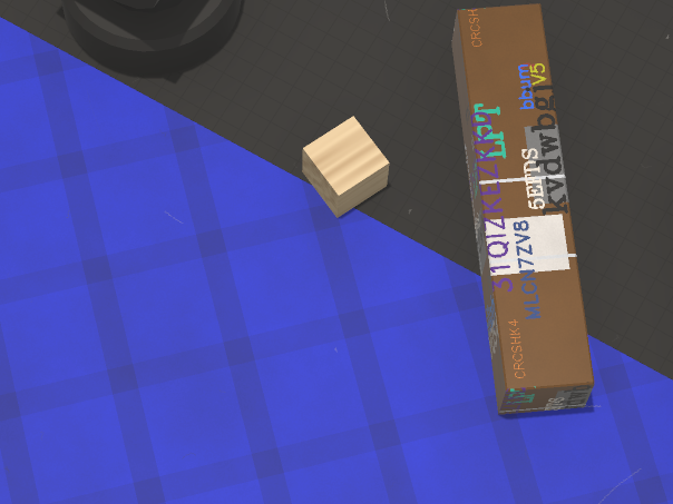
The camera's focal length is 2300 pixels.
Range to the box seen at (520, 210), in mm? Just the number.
1047
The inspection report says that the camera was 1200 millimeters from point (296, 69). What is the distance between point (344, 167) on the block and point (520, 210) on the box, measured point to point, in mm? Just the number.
91
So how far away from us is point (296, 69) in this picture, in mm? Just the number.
1200
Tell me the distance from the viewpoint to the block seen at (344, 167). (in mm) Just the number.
1148
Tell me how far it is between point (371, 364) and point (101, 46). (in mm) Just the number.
214
